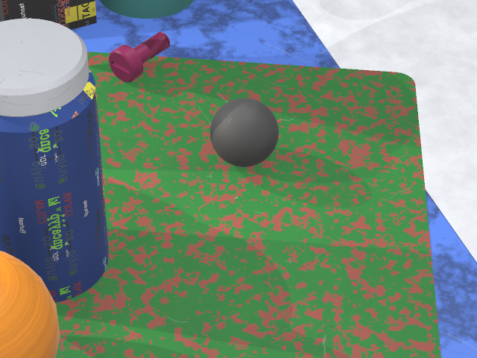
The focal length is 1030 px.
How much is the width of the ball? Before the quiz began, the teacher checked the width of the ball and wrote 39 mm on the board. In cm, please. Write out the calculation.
Real span = 3.9 cm (as stated)
So the width is 3.9 cm.
